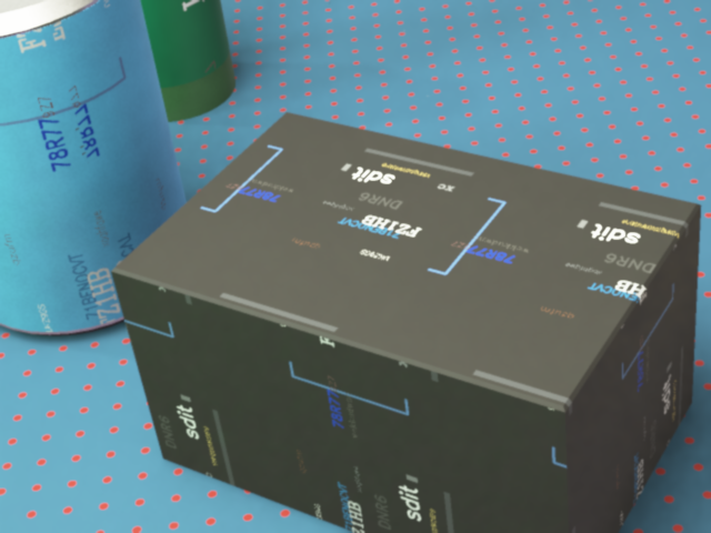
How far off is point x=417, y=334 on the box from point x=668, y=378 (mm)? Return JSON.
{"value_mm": 77}
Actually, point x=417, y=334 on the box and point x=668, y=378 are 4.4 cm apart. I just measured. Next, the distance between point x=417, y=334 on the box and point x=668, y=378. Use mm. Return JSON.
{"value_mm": 44}
